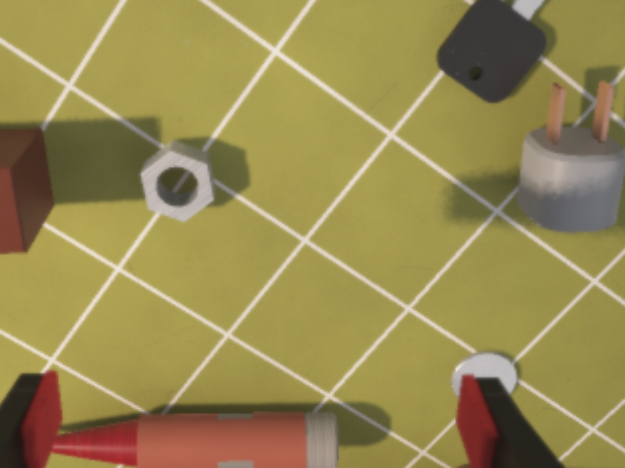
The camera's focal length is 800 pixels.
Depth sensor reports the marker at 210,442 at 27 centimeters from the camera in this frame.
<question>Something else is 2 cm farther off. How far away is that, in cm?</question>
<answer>29 cm</answer>
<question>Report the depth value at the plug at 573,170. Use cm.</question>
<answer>approx. 22.5 cm</answer>
